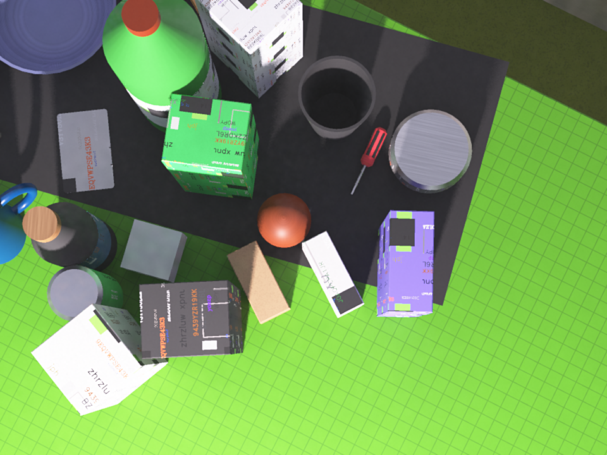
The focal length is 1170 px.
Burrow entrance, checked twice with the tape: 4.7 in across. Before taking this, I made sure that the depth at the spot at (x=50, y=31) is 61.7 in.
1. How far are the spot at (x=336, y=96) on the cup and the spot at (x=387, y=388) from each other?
Around 15.4 in
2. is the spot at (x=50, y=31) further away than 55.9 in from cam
Yes
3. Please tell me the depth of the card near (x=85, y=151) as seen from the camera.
Around 61.2 in
